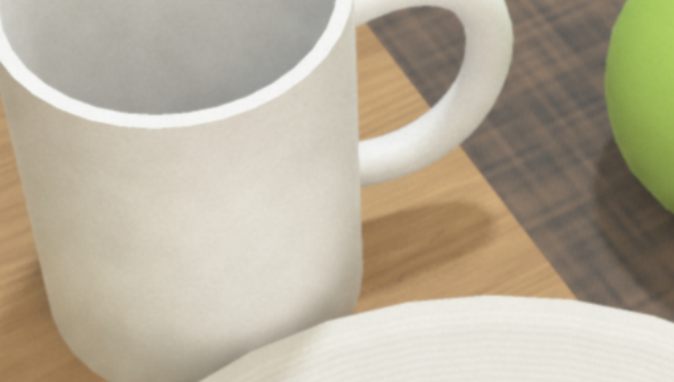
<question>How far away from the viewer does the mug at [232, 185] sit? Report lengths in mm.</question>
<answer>around 387 millimeters</answer>
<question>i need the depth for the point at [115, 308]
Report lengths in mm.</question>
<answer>around 420 millimeters</answer>
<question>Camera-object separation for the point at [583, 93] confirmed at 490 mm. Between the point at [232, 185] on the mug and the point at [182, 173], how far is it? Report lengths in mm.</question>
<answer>around 11 millimeters</answer>
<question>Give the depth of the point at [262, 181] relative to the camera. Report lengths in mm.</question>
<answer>around 387 millimeters</answer>
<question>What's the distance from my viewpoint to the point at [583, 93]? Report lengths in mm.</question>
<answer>490 millimeters</answer>
